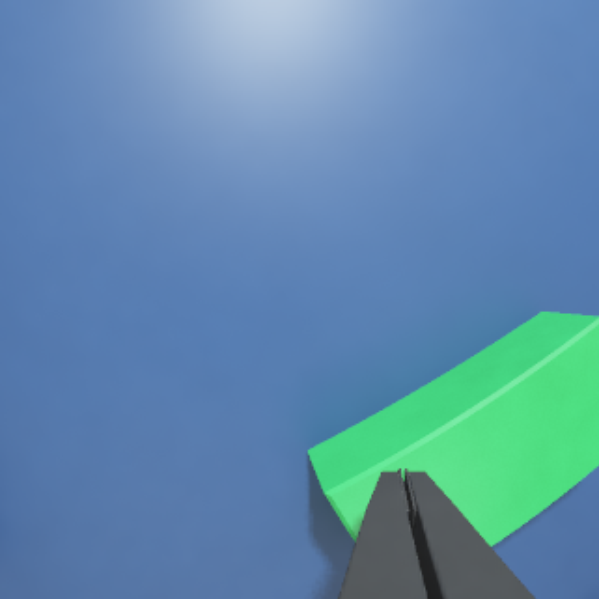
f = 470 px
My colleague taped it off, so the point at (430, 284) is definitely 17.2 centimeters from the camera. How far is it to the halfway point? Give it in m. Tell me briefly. It works out to 0.086 metres.
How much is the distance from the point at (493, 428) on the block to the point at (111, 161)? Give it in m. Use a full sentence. The direct distance between the point at (493, 428) on the block and the point at (111, 161) works out to 0.159 metres.
